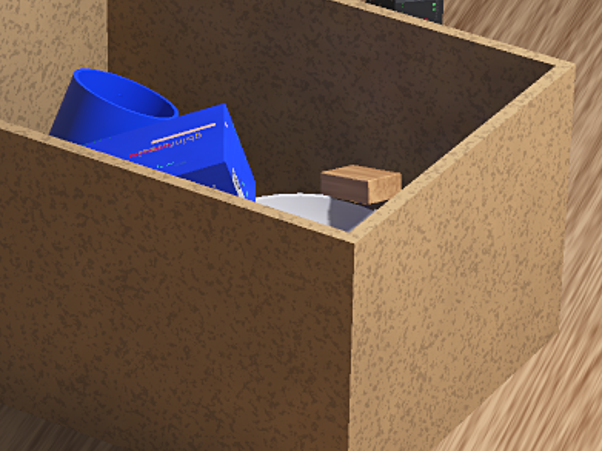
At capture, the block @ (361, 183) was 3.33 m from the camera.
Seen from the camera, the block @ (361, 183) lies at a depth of 3.33 m.
